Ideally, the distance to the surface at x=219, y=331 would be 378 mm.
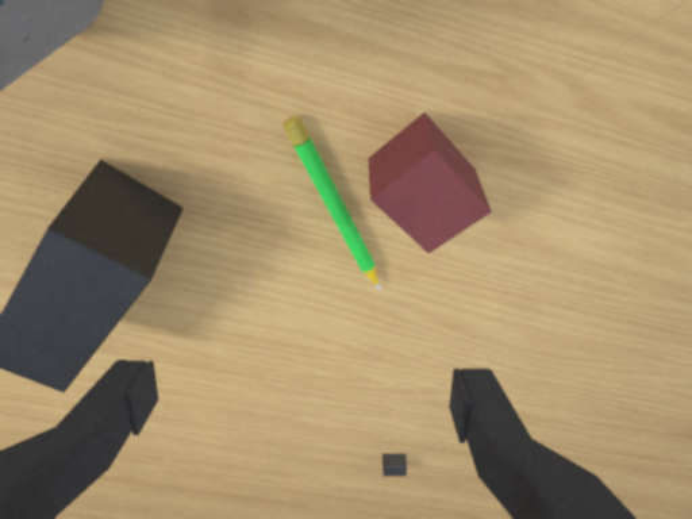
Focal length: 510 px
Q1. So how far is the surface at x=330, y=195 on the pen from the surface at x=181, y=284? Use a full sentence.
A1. Measured point to point, the surface at x=330, y=195 on the pen and the surface at x=181, y=284 are 114 mm apart.

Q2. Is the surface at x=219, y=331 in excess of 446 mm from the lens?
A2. no

